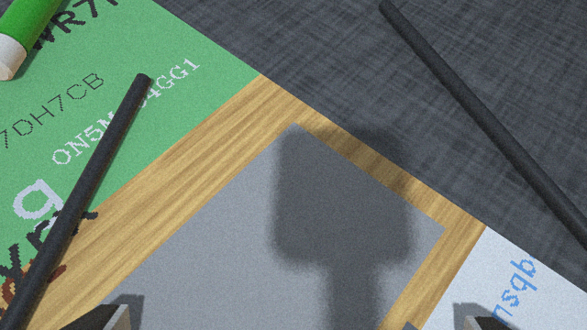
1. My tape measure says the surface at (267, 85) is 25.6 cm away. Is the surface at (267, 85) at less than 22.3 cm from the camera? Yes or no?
No
